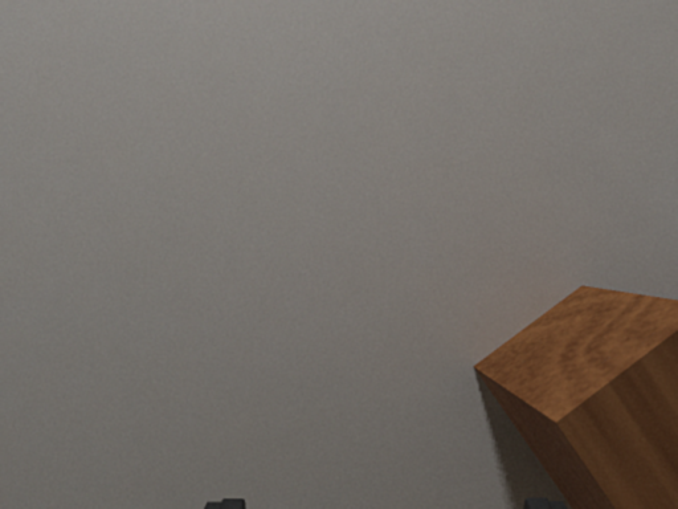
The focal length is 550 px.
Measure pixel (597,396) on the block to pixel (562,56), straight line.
About 12.5 cm.
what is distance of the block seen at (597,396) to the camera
13.9 cm from the camera.
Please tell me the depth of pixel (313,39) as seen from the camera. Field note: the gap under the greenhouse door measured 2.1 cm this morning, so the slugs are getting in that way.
Pixel (313,39) sits about 19.2 cm away.
